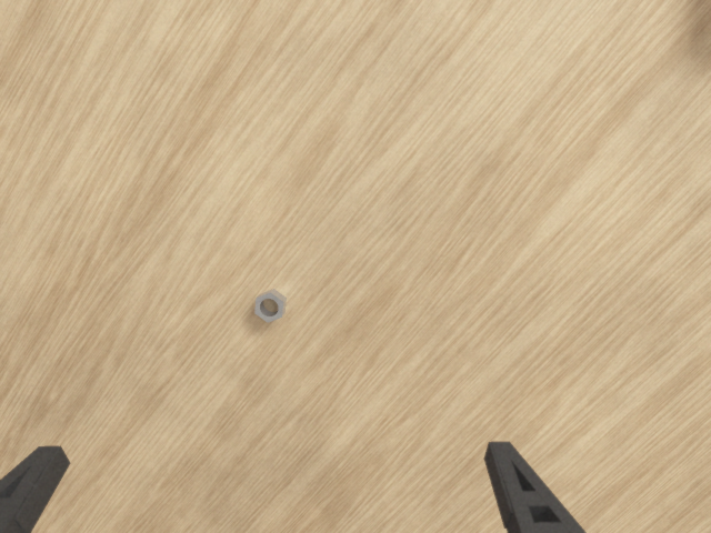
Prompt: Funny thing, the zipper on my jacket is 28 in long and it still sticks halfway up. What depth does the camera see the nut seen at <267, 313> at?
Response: 8 in

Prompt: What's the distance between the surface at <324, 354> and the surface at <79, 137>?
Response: 5.8 in

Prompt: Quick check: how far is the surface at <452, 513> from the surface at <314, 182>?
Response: 7.2 in

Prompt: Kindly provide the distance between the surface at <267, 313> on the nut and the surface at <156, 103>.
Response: 4.1 in

